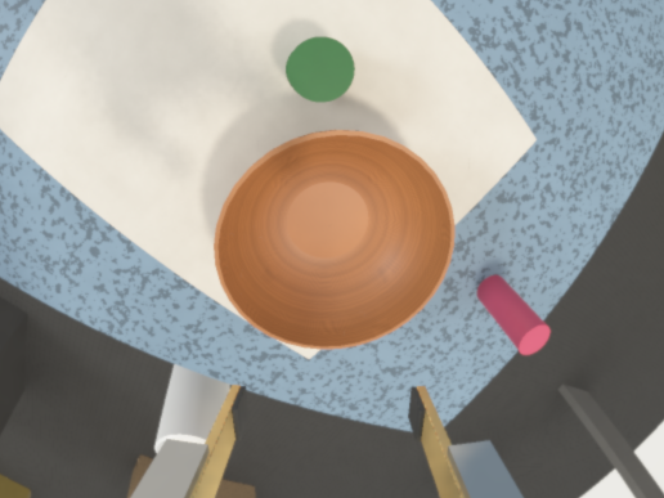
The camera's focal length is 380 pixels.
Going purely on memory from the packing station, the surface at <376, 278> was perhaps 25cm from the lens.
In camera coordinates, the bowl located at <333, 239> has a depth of 31.3cm.
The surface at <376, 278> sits 31.8cm from the camera.
